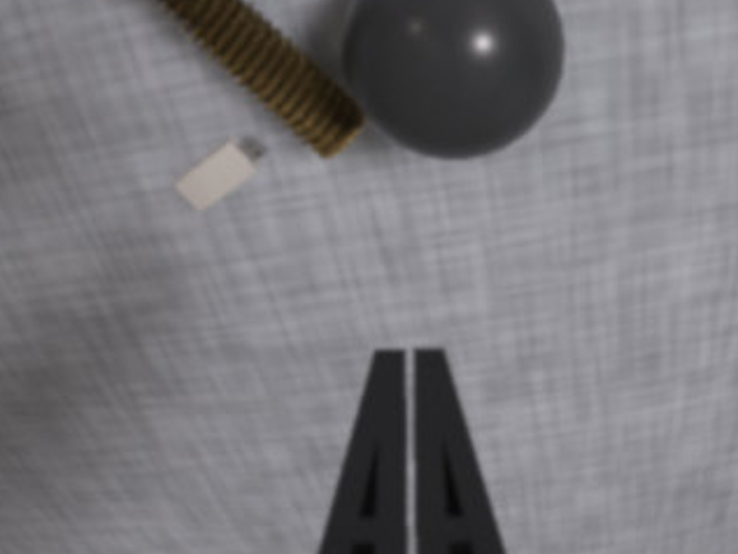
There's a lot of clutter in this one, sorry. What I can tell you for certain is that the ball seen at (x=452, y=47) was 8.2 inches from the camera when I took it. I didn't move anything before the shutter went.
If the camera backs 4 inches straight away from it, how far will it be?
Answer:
12.2 inches
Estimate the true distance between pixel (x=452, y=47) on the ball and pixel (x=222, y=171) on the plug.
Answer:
~5.4 inches
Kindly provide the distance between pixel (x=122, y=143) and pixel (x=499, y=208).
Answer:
~6.6 inches
